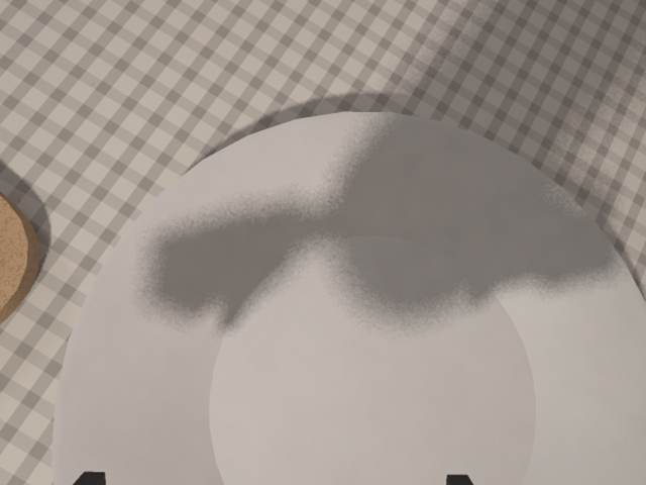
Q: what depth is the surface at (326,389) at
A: 19.6 cm or so.
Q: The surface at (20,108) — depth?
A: Estimated at 20.6 cm.
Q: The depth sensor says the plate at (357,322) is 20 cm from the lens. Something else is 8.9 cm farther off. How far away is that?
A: Going by the figure you gave, it's 28.9 cm.
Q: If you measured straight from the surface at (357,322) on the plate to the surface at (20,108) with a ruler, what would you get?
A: It comes to 17.2 cm.
